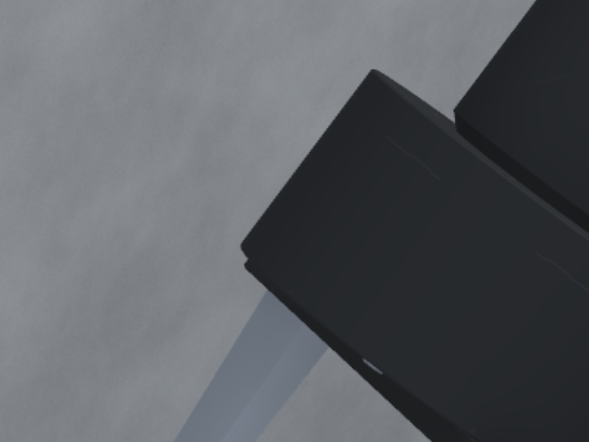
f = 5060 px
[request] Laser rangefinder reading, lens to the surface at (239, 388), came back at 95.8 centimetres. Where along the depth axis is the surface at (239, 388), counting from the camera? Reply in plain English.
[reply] Seen from the camera, the surface at (239, 388) lies at a depth of 95.8 centimetres.
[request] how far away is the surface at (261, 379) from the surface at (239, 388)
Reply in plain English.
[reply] Measured point to point, the surface at (239, 388) and the surface at (261, 379) are 0.6 centimetres apart.
